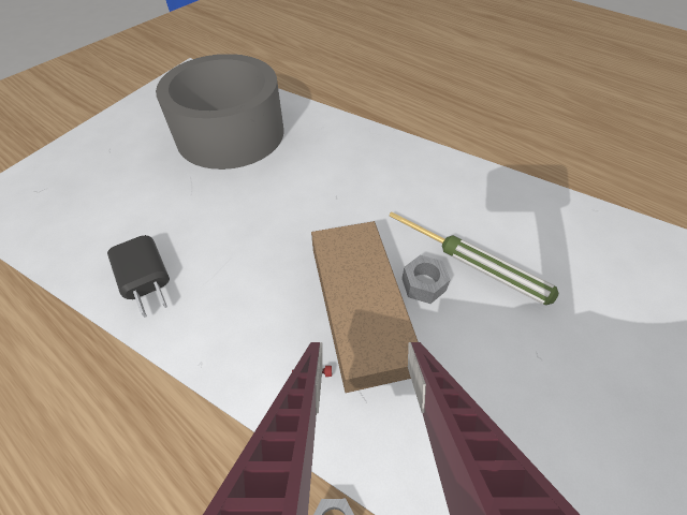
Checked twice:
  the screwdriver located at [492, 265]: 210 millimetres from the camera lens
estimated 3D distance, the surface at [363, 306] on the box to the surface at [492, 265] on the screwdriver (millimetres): 74
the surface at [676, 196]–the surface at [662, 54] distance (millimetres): 201
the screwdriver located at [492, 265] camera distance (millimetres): 210
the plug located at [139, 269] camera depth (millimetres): 205
